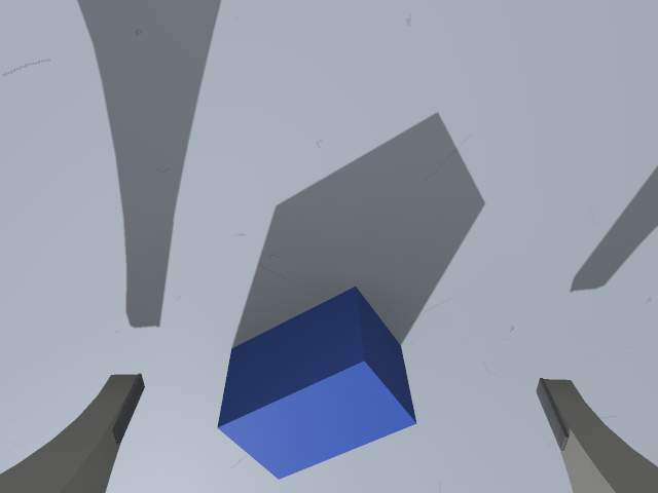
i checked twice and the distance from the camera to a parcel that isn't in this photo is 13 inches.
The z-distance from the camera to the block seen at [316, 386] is 4 inches.
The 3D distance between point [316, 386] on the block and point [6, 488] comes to 2 inches.
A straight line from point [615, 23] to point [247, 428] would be 4 inches long.
